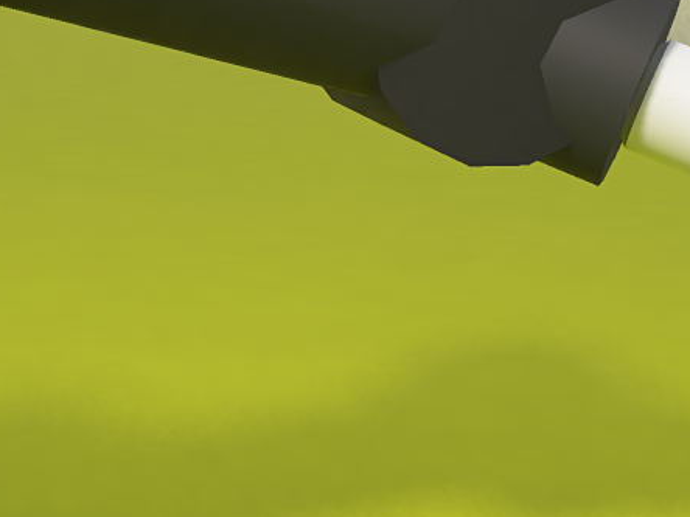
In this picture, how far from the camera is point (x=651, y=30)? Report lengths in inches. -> 20.4
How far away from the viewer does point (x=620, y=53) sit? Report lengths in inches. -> 20.3
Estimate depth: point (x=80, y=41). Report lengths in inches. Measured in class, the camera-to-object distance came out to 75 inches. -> 75
